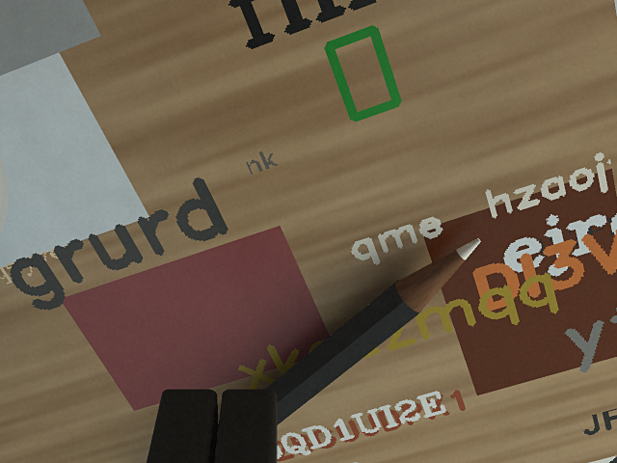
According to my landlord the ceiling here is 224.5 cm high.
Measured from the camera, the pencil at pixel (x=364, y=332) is 13.6 cm away.
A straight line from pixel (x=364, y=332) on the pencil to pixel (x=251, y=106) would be 4.7 cm long.
